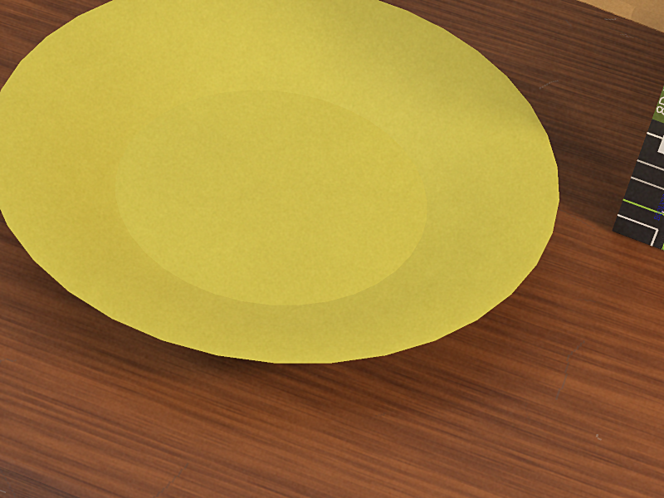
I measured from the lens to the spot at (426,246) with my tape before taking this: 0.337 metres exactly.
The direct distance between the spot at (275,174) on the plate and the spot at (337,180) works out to 0.015 metres.
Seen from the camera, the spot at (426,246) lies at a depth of 0.337 metres.
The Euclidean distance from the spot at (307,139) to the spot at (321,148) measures 0.005 metres.
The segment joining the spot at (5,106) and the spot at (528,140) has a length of 0.124 metres.
